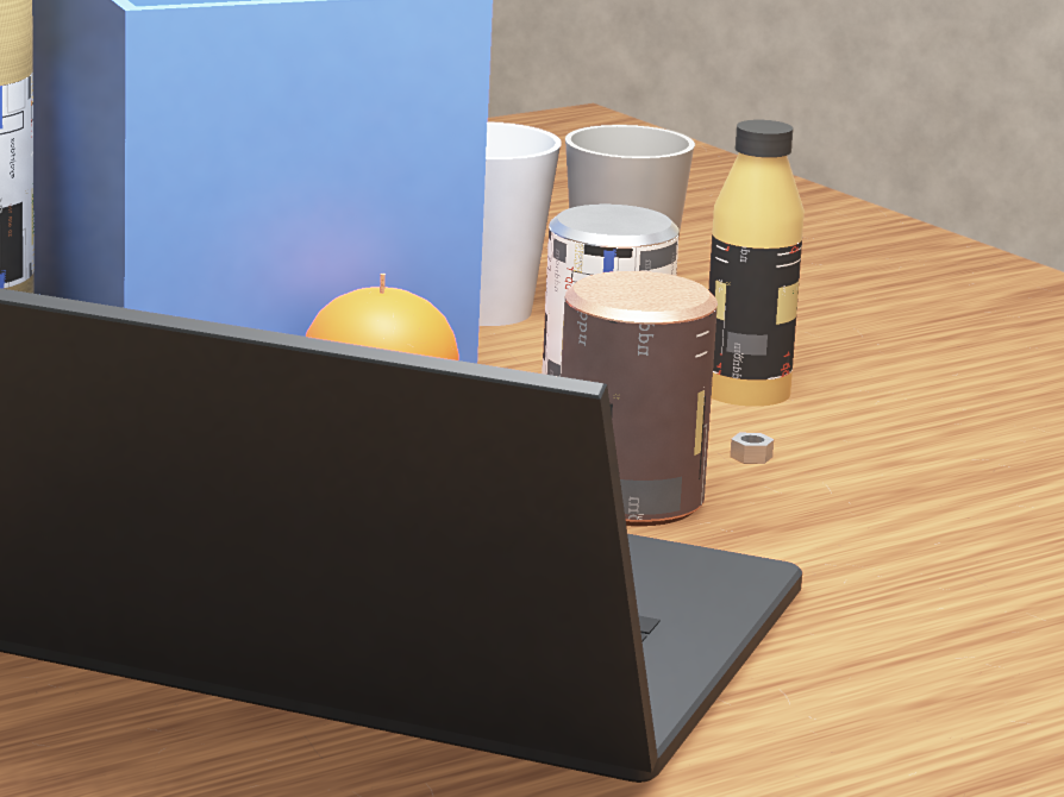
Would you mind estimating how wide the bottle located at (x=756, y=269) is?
5 cm
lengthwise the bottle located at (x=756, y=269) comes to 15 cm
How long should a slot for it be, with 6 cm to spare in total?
21 cm
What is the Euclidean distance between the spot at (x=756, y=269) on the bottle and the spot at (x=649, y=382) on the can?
19 cm
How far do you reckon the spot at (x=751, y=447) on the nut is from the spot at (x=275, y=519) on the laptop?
44 cm
